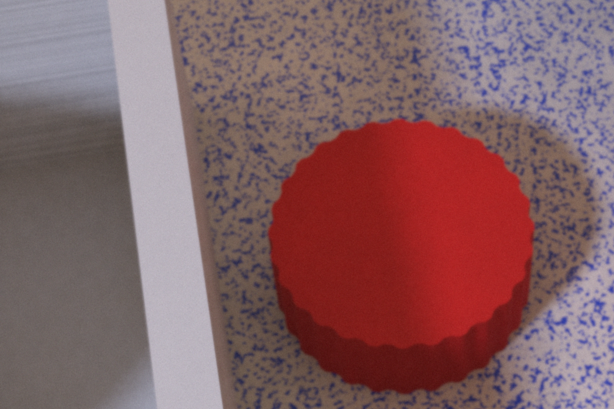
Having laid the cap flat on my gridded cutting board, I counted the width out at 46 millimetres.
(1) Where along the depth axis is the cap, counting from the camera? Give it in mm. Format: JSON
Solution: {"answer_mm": 305}
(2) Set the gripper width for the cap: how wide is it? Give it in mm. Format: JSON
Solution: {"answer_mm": 46}
